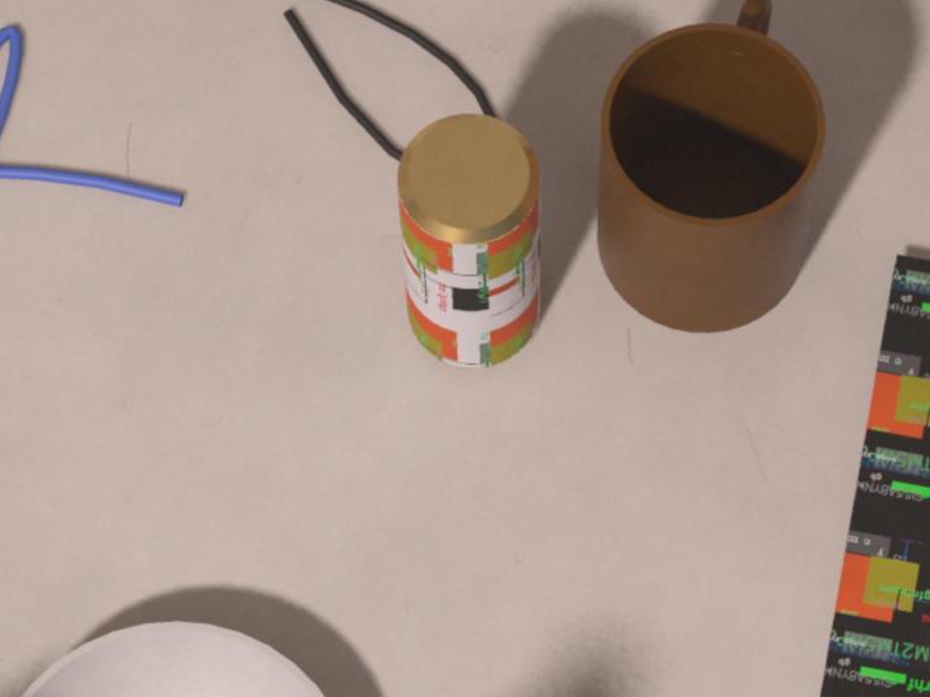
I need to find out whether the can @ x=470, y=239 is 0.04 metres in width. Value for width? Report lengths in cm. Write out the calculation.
Distance ≈ 143.2 cm
Edge pixels: (401, 241), (539, 241)
Apparent size = 539 - 401 = 138 px
Focal length ≈ 3810 px
True size = distance * apparent size / focal length = 143.2 * 138 / 3810 = 5.2 cm
